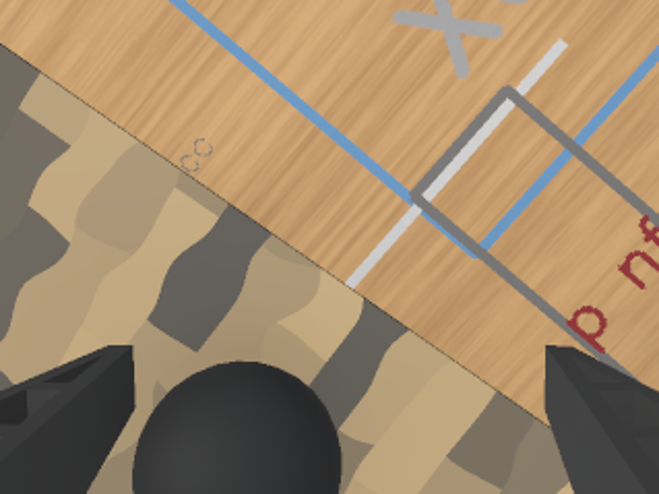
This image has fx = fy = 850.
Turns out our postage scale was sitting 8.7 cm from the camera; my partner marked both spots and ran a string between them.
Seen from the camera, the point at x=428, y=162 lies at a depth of 17.5 cm.
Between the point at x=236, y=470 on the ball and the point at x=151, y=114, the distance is 7.4 cm.
